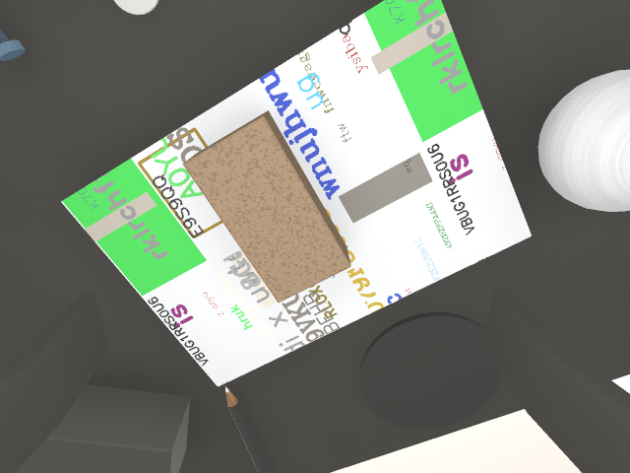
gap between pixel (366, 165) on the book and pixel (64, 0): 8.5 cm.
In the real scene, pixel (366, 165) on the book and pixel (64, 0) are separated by 8.5 cm, point to point.
